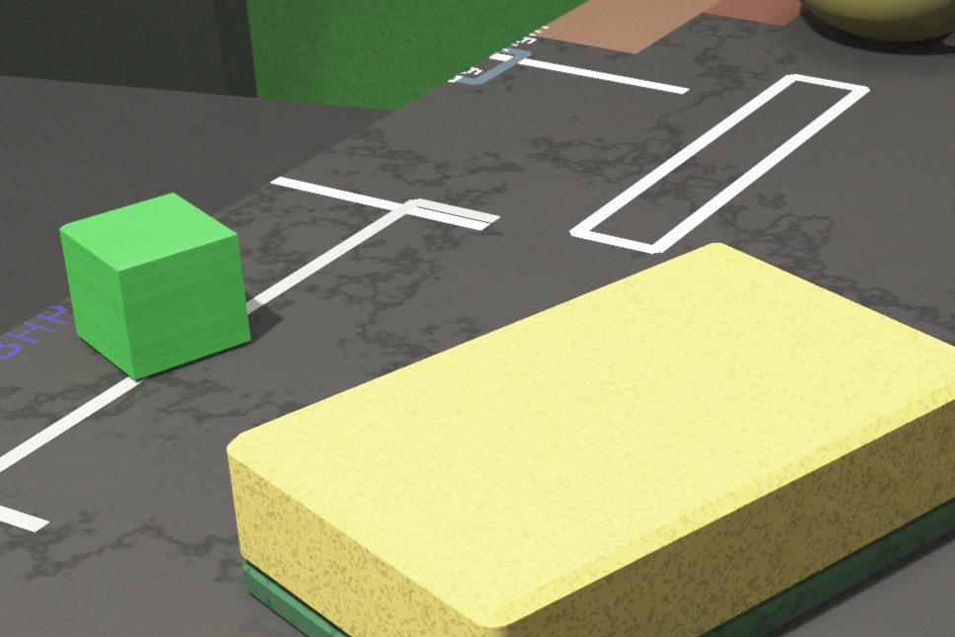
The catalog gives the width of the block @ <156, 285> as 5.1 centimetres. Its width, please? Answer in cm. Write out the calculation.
Physical size = 5.1 cm (your figure)
So the width is 5.1 cm.
